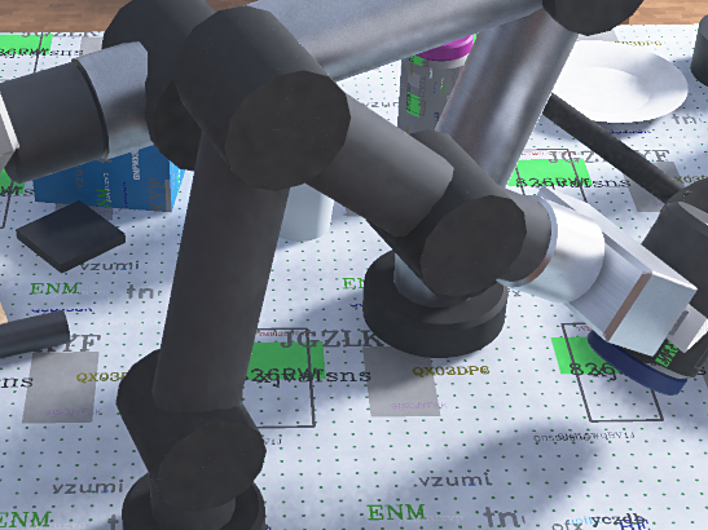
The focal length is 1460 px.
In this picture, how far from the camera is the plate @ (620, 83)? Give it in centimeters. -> The distance from the camera to the plate @ (620, 83) is 150.8 centimetres.
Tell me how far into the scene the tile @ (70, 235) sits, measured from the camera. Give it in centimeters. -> The scene depth at the tile @ (70, 235) is 125.6 centimetres.
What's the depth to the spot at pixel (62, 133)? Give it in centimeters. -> The z-distance from the camera to the spot at pixel (62, 133) is 89.5 centimetres.
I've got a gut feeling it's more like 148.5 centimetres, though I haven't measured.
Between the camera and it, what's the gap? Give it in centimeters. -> The distance from the camera to the spot at pixel (62, 133) is 89.5 centimetres.
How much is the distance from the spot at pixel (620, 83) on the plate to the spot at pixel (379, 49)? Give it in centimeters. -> The vector from the spot at pixel (620, 83) on the plate to the spot at pixel (379, 49) has a length of 58.9 centimetres.
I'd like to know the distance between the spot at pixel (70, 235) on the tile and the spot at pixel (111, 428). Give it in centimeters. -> A string stretched from the spot at pixel (70, 235) on the tile to the spot at pixel (111, 428) would measure 23.8 centimetres.
